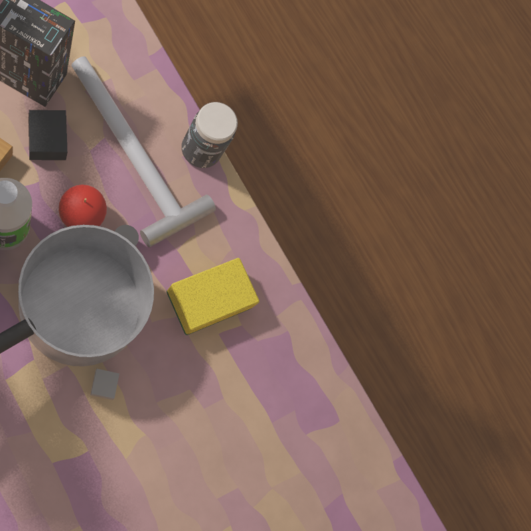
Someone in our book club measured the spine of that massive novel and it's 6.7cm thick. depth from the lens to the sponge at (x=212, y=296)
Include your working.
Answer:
Actual size ≈ 7.1 cm
Edge pixels: (202, 271), (222, 320)
Size in the image = √((222 - 202)² + (320 - 271)²) = 53 px
Focal length ≈ 890 px
Distance = focal length · actual size / size in the image = 890 · 7.1 / 53 = 119.2 cm
